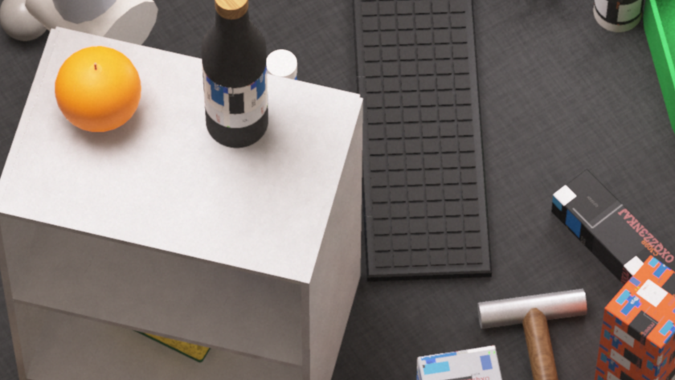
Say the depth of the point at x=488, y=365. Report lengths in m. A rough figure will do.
3.4

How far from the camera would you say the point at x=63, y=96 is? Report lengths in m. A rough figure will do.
3.5

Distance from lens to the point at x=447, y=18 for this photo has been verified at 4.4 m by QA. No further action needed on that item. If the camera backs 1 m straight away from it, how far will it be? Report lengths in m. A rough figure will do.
5.4

